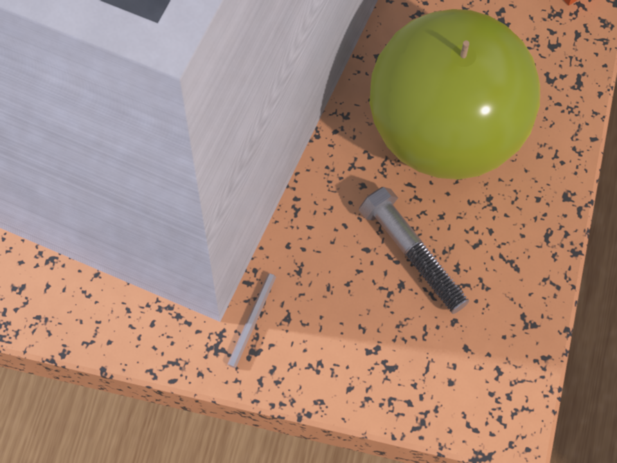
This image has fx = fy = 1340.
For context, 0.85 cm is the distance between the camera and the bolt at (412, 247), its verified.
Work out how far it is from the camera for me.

I think there's been a mix-up: it looks like 59 cm, not 0.85 cm.

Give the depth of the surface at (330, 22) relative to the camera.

approx. 56 cm

